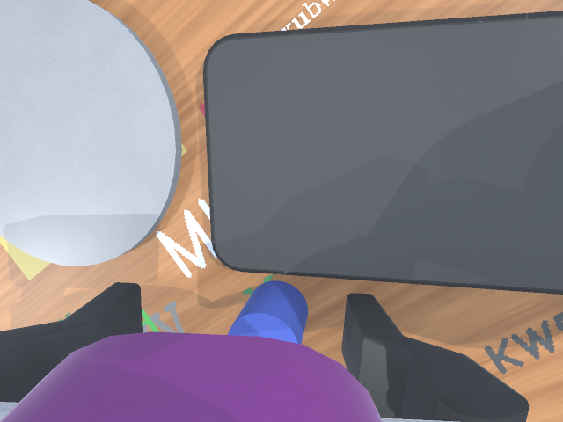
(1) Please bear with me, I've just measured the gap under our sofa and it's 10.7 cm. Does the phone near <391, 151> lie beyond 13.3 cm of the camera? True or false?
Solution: False.
